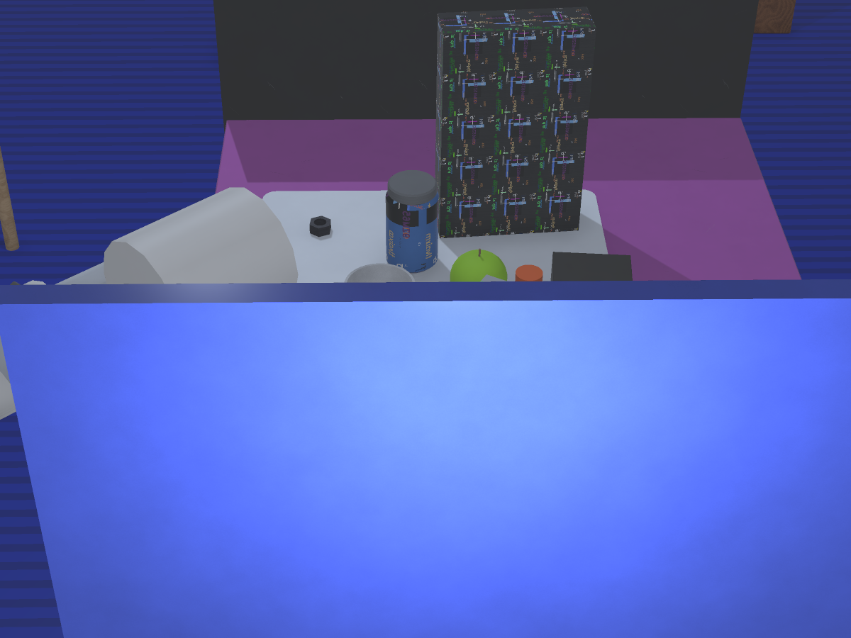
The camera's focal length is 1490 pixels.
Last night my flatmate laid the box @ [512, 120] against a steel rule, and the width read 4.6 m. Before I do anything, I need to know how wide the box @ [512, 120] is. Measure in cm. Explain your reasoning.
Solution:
4.6 m can't be right, so I'll go by the picture.
Depth ≈ 182.1 cm
Opposite edges: (436, 121), (587, 123)
Size in pixels = √((587 - 436)² + (123 - 121)²) = 151 px
True size = depth × size in pixels / focal length = 182.1 × 151 / 1490 = 18.5 cm
